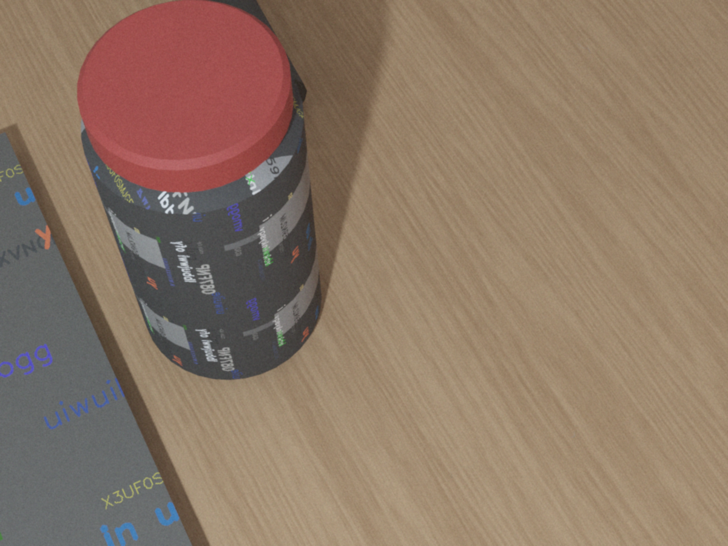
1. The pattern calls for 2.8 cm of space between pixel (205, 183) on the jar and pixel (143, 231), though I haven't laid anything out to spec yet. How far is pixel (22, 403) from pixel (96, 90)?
Roughly 13.7 cm in a straight line.
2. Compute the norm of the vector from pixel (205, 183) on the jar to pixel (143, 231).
Somewhere around 3.3 cm.
